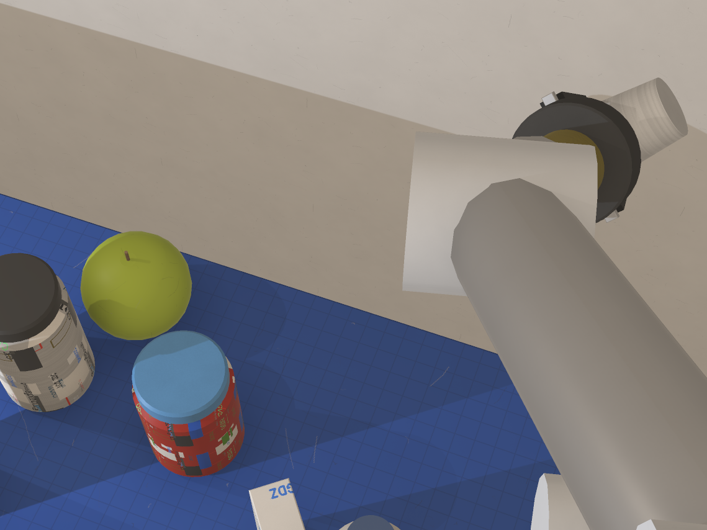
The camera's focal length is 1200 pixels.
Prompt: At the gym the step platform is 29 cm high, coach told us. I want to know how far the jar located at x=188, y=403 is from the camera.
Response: 78.6 cm.

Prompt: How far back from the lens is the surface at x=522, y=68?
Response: 115.2 cm.

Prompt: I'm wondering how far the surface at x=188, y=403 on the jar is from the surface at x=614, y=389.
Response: 39.6 cm.

